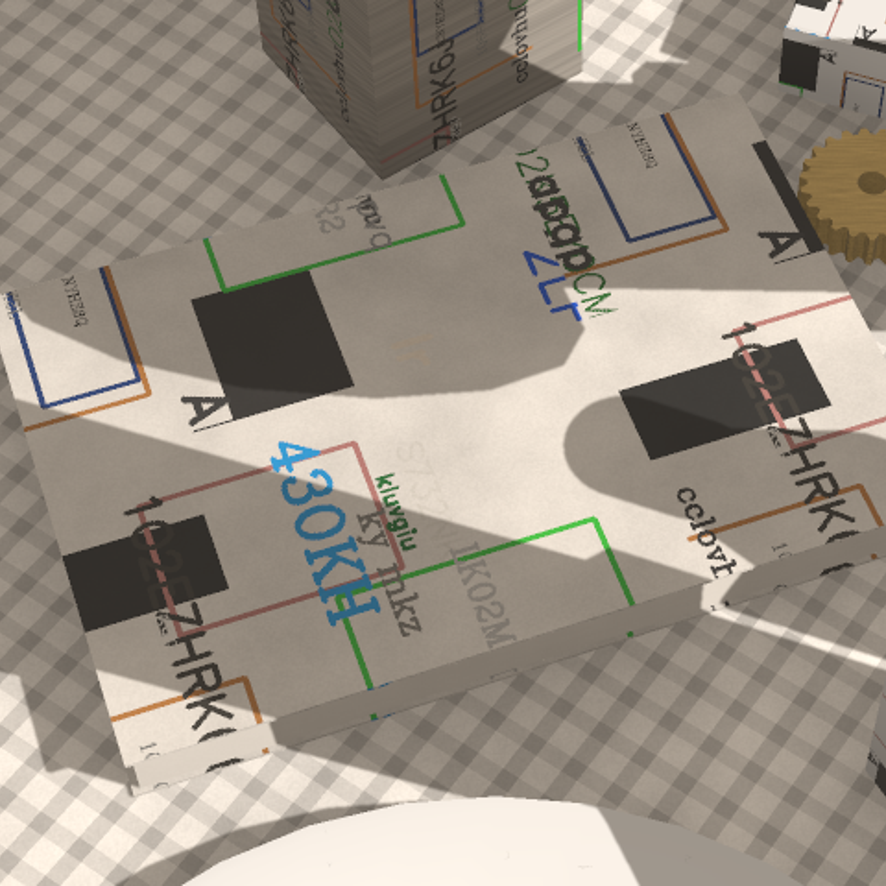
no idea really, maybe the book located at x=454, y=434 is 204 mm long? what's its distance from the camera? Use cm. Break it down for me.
Physical size ≈ 22.2 cm
Edges: (59, 548), (856, 308)
Apparent size = sqrt((856 - 59)^2 + (548 - 308)^2) = 832 px
Focal length ≈ 2500 px
Distance = focal length * physical size / apparent size = 2500 * 22.2 / 832 = 66.7 cm
